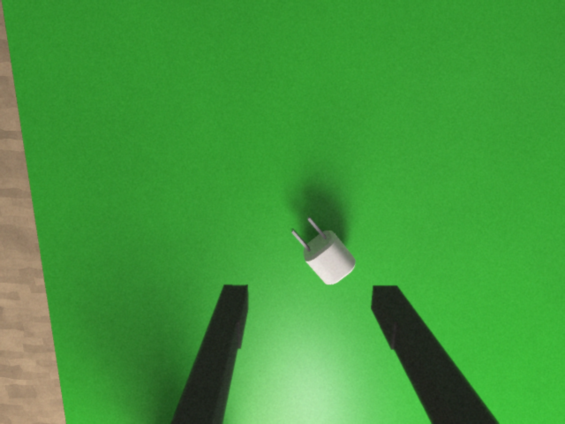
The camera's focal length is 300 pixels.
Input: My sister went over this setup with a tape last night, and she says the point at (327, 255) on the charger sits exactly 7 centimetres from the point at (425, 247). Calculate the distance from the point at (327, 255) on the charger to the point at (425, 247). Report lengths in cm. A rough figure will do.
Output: 7
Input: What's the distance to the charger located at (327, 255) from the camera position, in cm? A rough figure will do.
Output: 16
